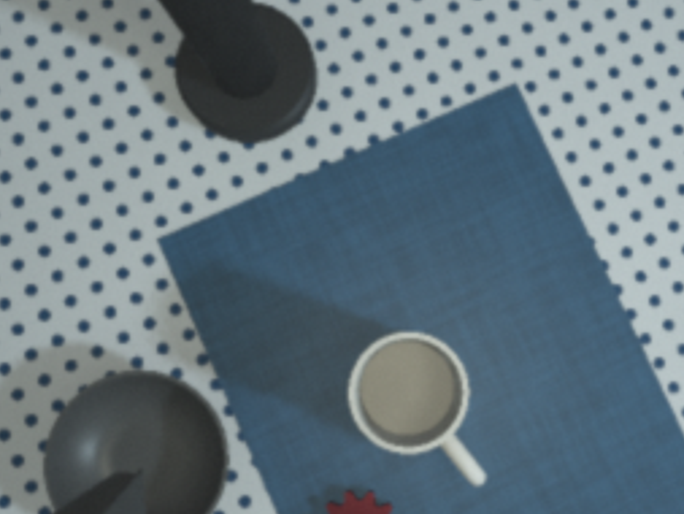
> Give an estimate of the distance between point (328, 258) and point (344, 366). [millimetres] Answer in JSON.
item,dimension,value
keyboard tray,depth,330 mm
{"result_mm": 71}
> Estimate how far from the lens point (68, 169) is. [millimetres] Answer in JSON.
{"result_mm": 555}
